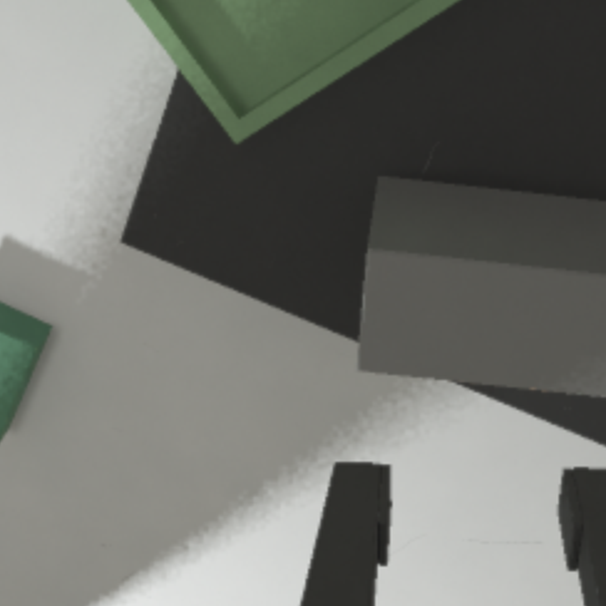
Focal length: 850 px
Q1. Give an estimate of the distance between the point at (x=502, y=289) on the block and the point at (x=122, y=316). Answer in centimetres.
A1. The Euclidean distance from the point at (x=502, y=289) on the block to the point at (x=122, y=316) measures 17.6 centimeters.

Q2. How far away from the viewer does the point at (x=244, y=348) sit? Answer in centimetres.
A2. The point at (x=244, y=348) has a depth from the camera of 37.5 centimeters.

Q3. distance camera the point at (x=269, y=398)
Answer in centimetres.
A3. In camera coordinates, the point at (x=269, y=398) has a depth of 38.7 centimeters.

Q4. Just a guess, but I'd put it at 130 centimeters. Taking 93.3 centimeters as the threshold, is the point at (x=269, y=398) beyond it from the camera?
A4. Nope

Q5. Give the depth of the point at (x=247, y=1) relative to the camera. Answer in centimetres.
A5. The depth of the point at (x=247, y=1) is 29.5 centimeters.

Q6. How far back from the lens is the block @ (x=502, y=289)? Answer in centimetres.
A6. The camera is separated from the block @ (x=502, y=289) by 27 centimeters.

